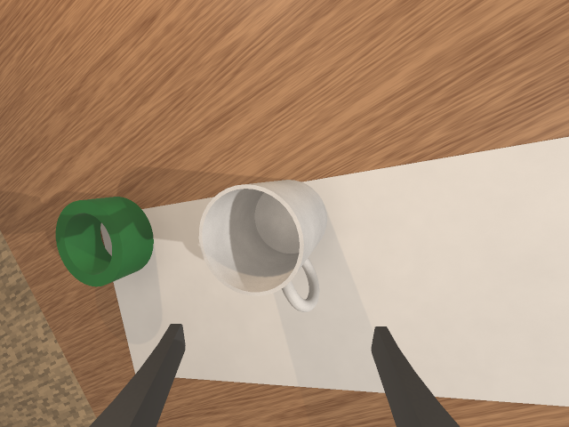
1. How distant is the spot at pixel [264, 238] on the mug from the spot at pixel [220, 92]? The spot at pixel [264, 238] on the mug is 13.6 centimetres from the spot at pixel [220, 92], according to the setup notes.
13.6 centimetres
